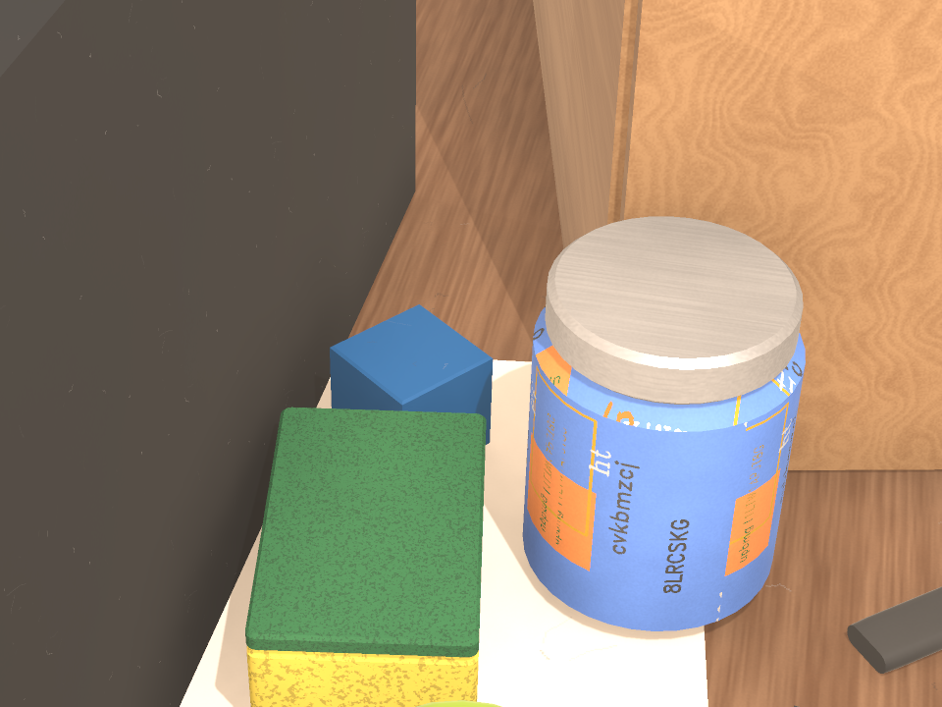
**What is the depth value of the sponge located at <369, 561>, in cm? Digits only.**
50.7

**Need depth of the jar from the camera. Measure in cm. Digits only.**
48.7

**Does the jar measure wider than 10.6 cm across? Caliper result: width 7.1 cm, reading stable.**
no

